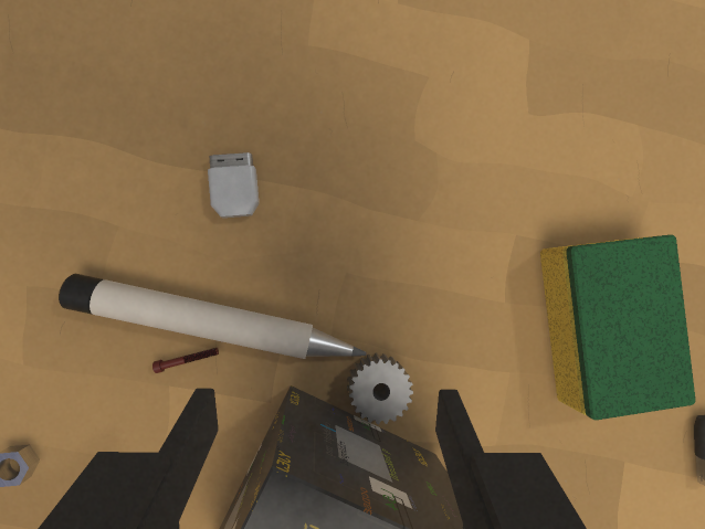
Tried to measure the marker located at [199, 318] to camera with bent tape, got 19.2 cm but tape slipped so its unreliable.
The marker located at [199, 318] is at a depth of 19.7 cm.
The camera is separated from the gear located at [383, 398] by 20.8 cm.
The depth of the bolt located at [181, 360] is 20.8 cm.
